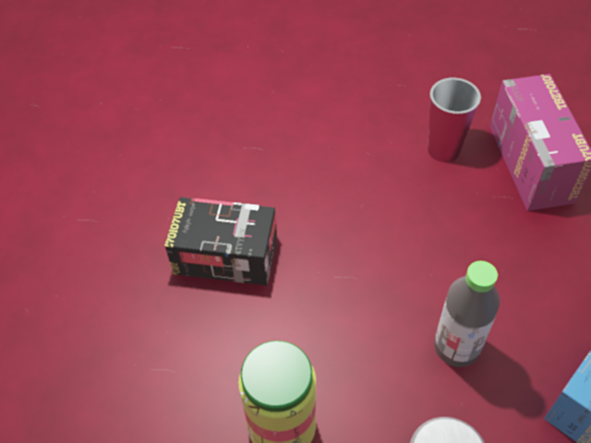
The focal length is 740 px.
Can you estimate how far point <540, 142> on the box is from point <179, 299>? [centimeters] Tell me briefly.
Around 51.3 centimeters.
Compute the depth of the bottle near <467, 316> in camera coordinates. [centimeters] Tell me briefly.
Around 79.4 centimeters.
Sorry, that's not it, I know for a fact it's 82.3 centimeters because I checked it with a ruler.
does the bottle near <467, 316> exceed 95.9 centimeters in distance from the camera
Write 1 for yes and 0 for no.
0
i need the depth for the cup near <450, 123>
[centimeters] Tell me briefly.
It's 103.6 centimeters away.
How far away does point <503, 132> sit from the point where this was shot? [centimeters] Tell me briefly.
The camera is 110.2 centimeters from point <503, 132>.
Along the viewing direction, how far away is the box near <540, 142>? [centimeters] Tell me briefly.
It's 100.4 centimeters away.
